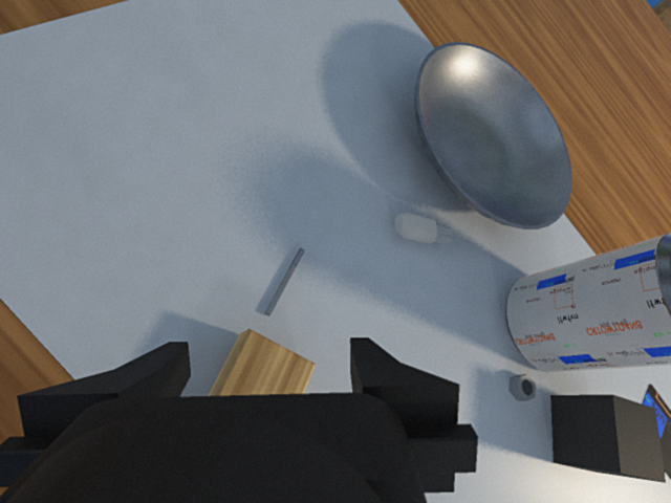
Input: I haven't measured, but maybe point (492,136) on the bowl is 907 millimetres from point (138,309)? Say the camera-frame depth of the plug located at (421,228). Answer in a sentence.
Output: The depth of the plug located at (421,228) is 280 millimetres.
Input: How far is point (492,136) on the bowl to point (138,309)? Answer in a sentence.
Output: Point (492,136) on the bowl and point (138,309) are 313 millimetres apart.
